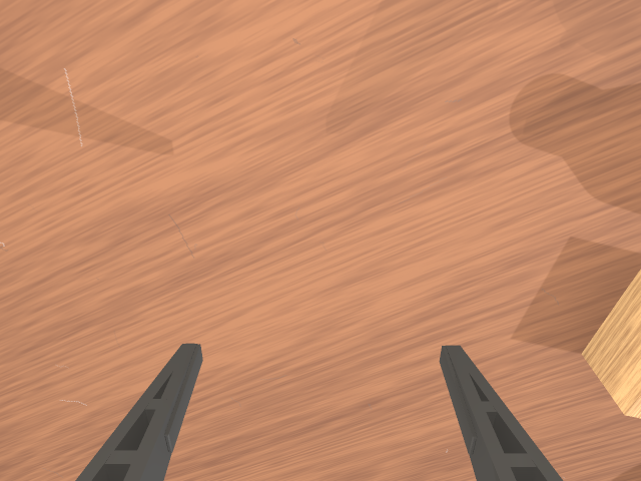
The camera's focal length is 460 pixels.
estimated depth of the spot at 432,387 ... 288 mm
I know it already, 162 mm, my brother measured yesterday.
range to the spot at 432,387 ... 162 mm
